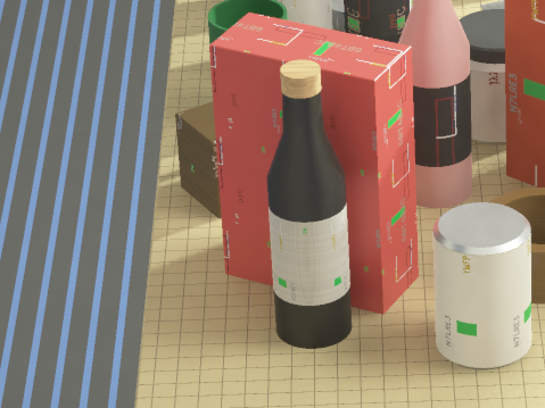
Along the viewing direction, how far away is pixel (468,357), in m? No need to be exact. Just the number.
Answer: 2.1
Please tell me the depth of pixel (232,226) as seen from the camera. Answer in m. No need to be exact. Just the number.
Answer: 2.2
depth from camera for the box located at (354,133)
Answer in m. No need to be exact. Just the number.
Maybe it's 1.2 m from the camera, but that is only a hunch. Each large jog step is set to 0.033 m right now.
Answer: 2.1
